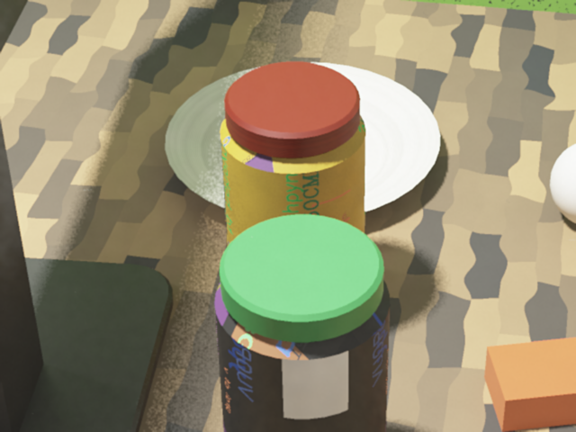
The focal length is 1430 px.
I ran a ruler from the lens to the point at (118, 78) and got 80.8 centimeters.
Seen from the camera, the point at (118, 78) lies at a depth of 80.8 centimeters.
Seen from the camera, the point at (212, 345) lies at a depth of 63.5 centimeters.
